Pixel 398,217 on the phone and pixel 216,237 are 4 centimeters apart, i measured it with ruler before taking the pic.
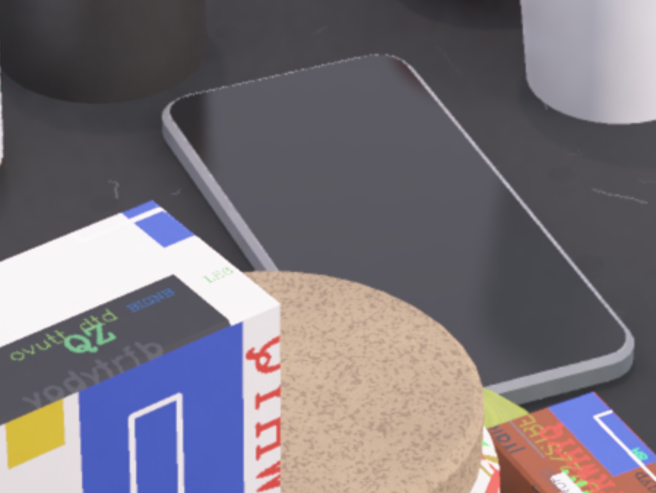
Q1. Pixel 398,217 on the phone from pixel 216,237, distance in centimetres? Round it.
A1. 4

